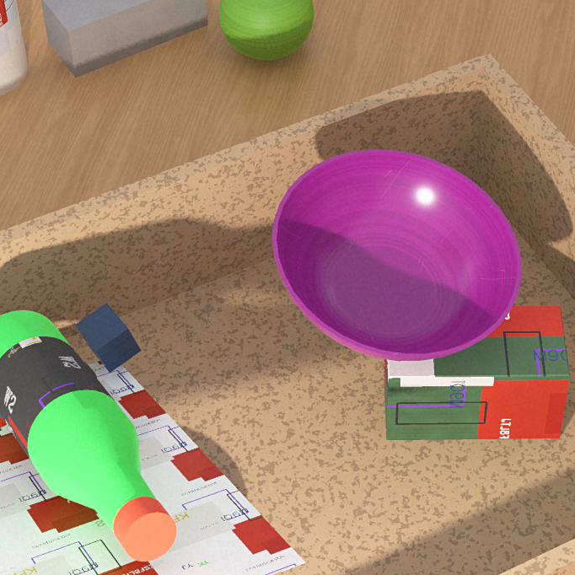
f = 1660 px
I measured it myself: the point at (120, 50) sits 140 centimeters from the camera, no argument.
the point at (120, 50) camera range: 140 centimeters
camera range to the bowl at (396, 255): 113.6 centimeters
